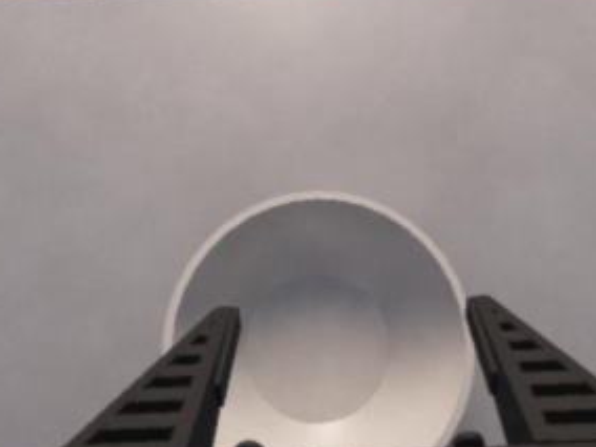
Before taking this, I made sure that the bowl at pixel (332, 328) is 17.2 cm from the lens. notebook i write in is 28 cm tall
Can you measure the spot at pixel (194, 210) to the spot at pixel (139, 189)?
about 1.8 cm
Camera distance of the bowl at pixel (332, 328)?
17.2 cm
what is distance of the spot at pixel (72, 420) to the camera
about 16.8 cm
